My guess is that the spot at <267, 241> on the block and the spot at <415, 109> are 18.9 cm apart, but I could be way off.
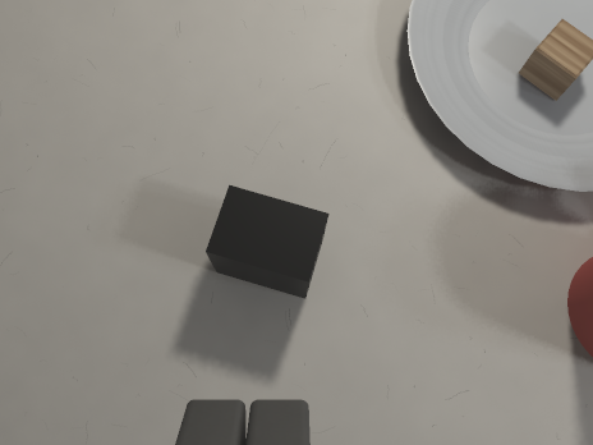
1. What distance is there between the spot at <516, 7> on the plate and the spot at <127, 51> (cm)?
27.7
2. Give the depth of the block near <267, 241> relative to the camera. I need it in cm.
31.6
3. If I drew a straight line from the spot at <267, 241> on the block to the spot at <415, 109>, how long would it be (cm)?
15.3
